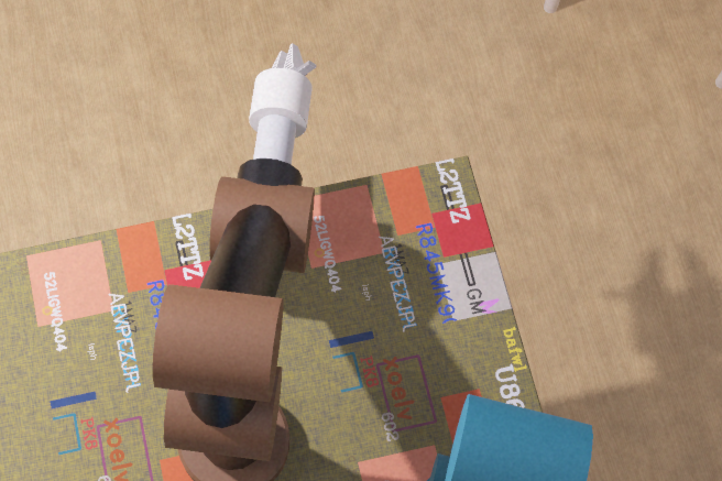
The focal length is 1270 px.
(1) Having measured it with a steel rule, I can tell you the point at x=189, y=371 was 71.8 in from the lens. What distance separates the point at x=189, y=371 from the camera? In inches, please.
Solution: 71.8 in.
